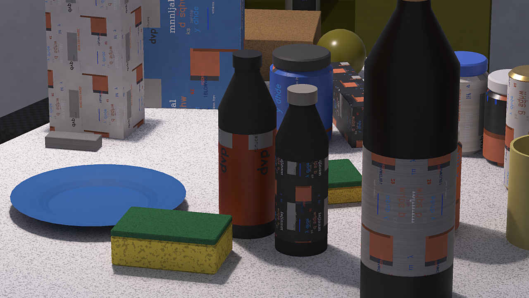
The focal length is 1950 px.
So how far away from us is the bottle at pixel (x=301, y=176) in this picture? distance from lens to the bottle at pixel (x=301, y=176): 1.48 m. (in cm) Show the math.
Distance from the camera = 148.0 cm (your figure)
No estimate is needed, so the answer is 148.0 cm.
